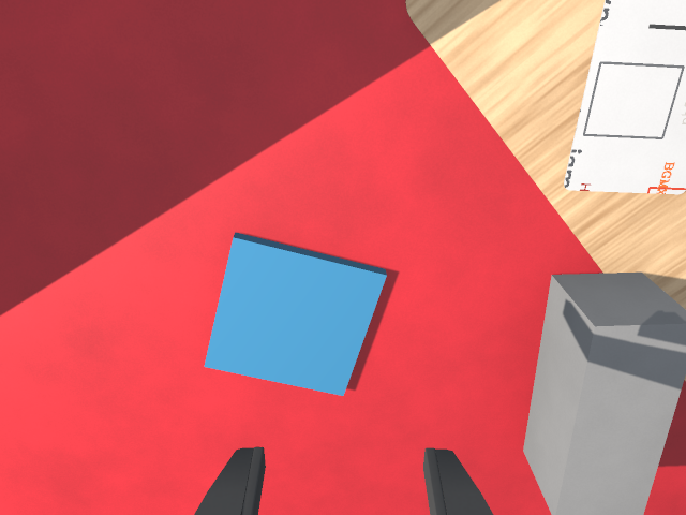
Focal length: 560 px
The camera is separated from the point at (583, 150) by 23 cm.
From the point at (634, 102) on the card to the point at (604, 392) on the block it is 11.8 cm.
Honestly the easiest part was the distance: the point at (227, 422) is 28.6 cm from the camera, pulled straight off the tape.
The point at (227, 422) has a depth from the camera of 28.6 cm.
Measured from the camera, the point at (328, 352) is 26.3 cm away.
